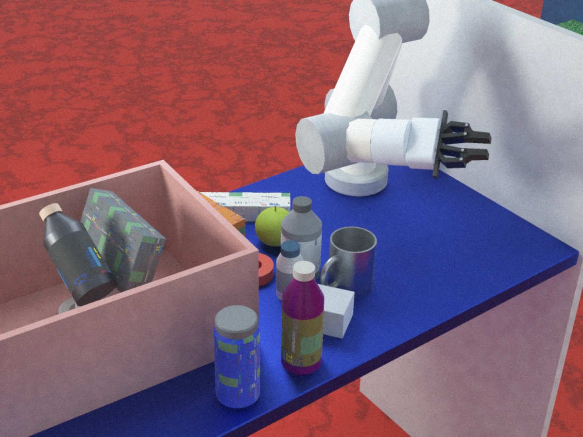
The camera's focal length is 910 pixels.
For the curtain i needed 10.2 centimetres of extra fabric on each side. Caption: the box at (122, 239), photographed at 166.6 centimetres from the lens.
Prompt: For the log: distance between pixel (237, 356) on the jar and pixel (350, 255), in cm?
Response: It comes to 39 cm.

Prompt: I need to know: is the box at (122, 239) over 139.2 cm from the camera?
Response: Yes.

